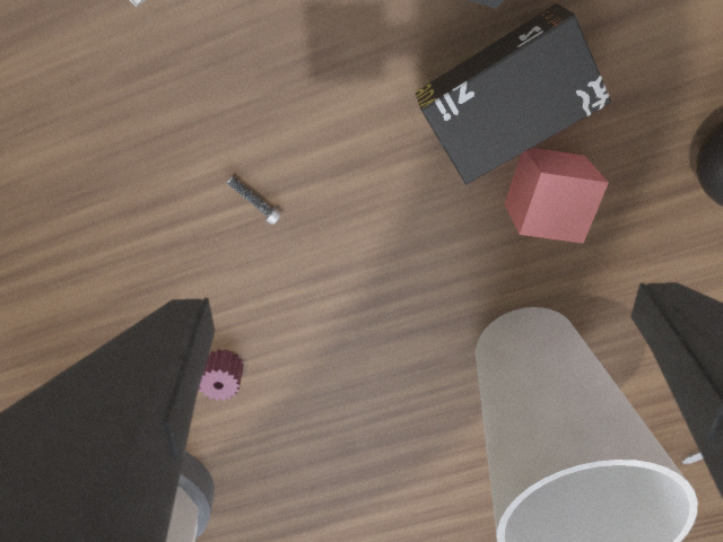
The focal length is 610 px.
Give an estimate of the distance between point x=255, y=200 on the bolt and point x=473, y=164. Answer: 9.9 centimeters
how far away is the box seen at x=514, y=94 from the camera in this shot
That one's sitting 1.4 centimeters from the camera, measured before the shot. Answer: That 1.4 centimeters doesn't fit this picture. I'd estimate 23.6 centimeters.
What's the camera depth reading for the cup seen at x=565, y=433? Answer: 23.9 centimeters
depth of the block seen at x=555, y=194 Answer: 25.4 centimeters
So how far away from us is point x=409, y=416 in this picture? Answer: 36.3 centimeters
